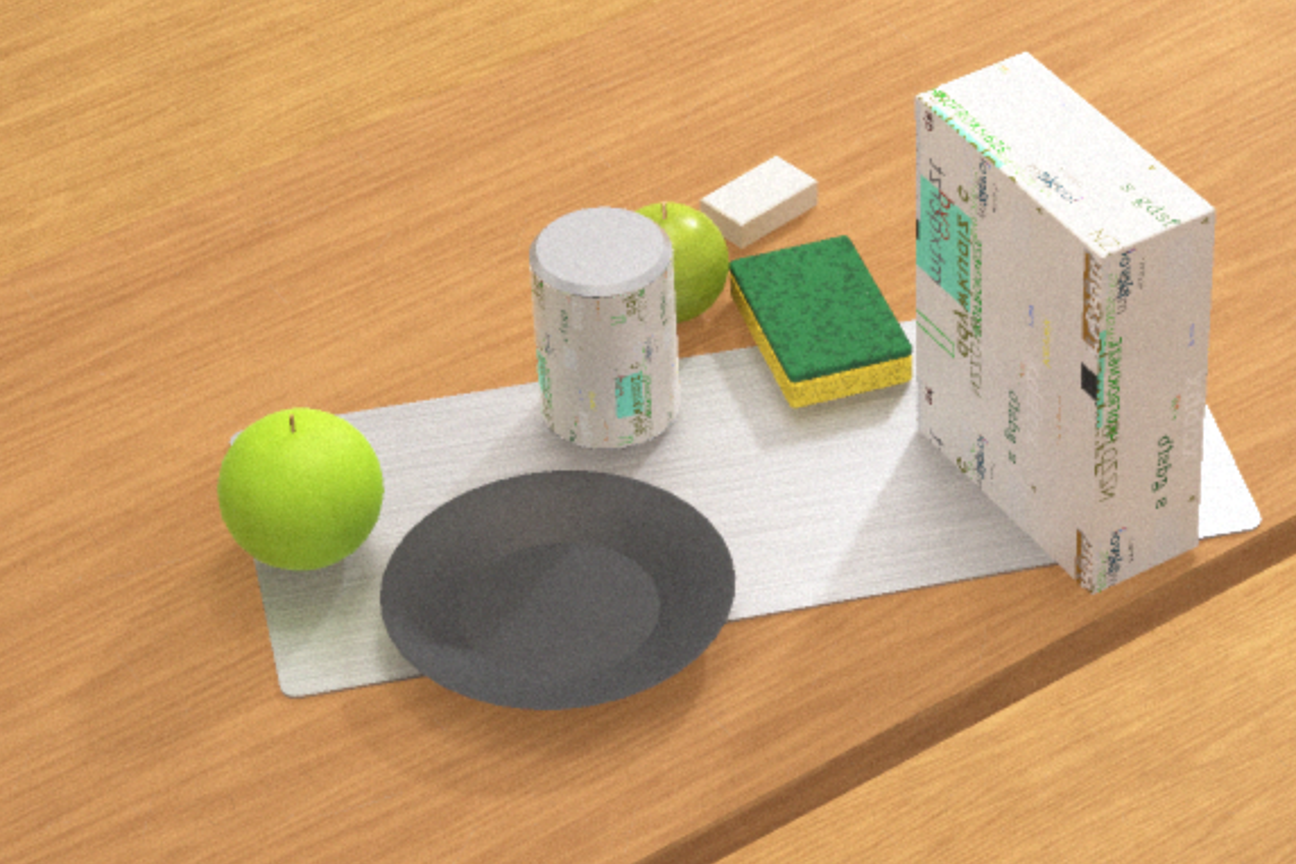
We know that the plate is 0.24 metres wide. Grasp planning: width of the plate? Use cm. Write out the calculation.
Real span = 24.0 cm (your figure)
No estimate is needed, so the answer is 24.0 cm.
